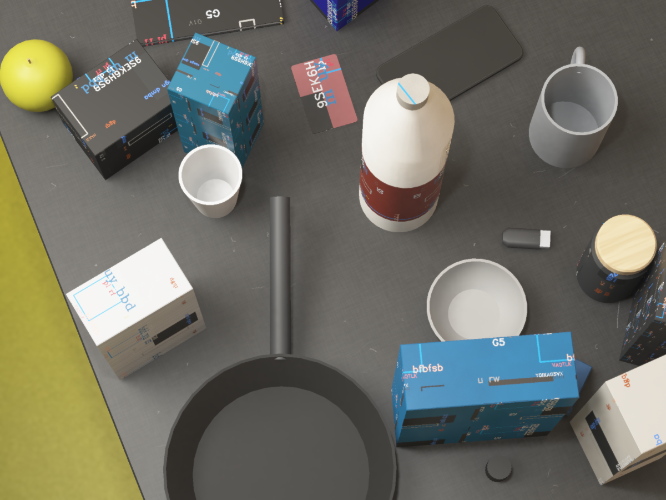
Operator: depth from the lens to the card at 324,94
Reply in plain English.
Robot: Estimated at 5.7 feet.
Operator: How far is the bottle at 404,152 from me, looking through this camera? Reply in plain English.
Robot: Estimated at 4.8 feet.
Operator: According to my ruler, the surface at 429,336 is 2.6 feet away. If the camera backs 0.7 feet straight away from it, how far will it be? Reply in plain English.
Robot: It works out to 3.3 feet.
